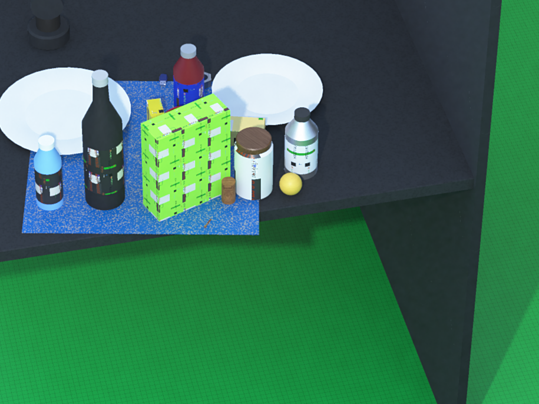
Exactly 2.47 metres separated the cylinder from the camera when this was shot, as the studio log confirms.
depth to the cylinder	2.47 metres.
